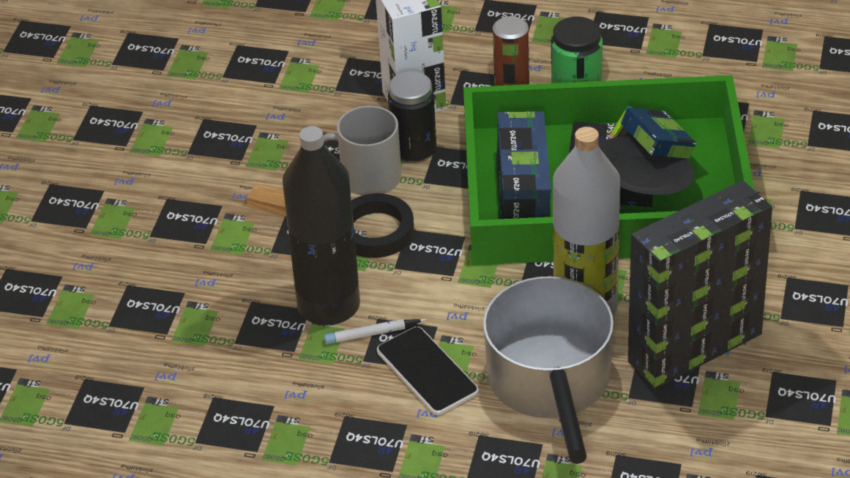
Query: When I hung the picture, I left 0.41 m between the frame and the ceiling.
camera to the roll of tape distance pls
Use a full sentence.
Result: The z-distance from the camera to the roll of tape is 3.15 m.
